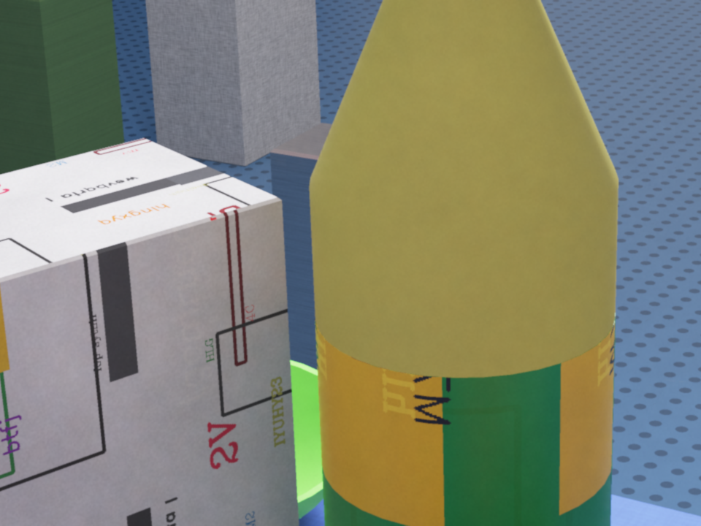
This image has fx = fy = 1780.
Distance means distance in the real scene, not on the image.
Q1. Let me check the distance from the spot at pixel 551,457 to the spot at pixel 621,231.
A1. 262.7 centimetres

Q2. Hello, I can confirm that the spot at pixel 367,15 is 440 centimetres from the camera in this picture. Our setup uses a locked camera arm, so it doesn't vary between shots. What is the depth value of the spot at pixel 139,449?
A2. 44 centimetres

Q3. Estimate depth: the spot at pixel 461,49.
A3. 40.4 centimetres

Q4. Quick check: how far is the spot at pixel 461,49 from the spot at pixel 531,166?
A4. 3.1 centimetres

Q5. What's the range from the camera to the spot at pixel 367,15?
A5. 440 centimetres

